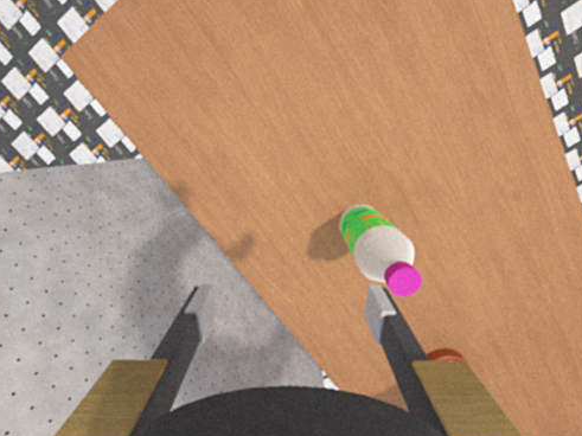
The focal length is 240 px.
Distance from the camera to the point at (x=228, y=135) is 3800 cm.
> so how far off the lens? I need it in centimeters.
Roughly 34.7 cm. The 3800 cm figure must have the wrong number or unit.
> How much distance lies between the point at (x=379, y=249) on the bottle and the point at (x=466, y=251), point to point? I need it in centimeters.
Approximately 24.3 cm.
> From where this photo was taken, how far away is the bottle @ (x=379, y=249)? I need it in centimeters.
Approximately 24.9 cm.
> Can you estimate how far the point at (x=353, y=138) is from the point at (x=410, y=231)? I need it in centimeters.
Approximately 17.3 cm.
